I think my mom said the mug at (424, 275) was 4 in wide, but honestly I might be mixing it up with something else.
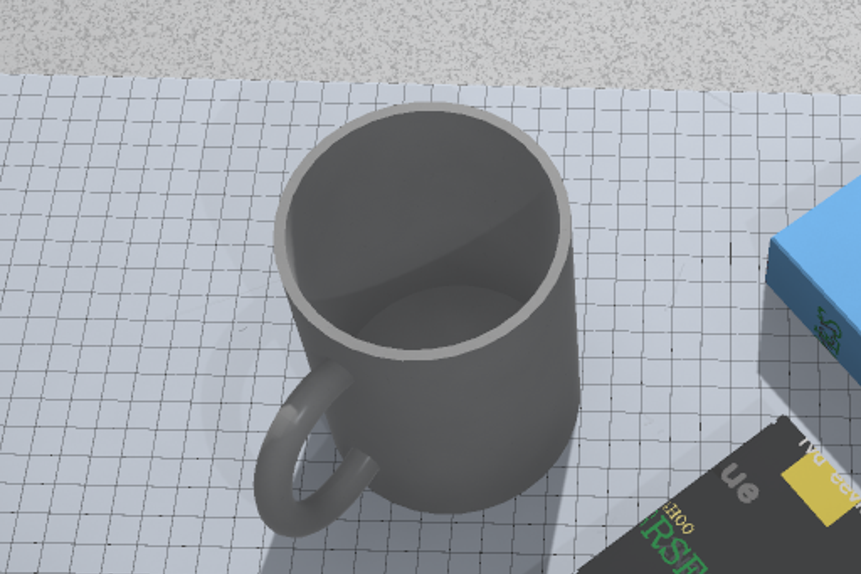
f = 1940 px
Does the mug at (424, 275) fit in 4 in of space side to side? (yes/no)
yes
